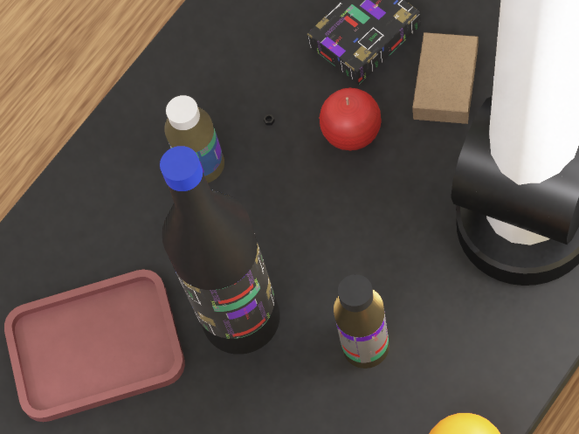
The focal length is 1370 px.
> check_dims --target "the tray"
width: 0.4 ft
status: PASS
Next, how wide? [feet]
0.4 ft
